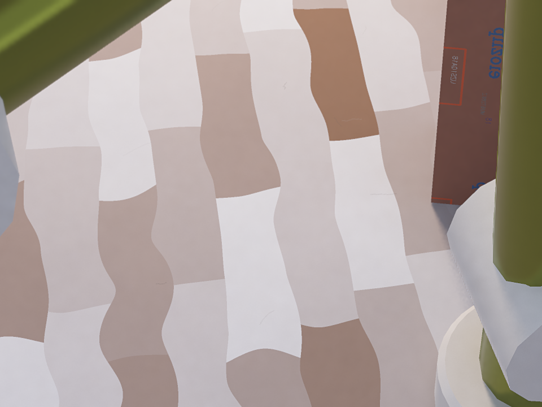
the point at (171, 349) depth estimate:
95 cm.
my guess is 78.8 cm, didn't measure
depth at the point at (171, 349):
95 cm.
